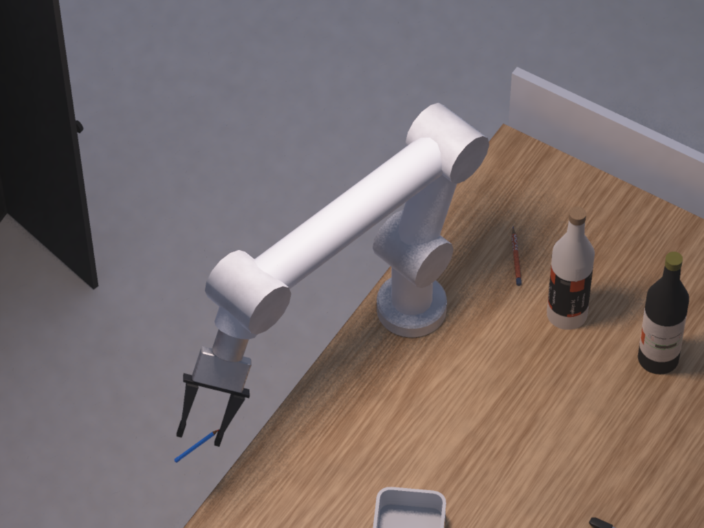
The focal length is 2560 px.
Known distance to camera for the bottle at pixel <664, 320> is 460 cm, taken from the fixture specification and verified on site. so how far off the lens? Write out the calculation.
Depth ≈ 460.0 cm, as given
There's nothing to calculate: the depth is 460.0 cm.
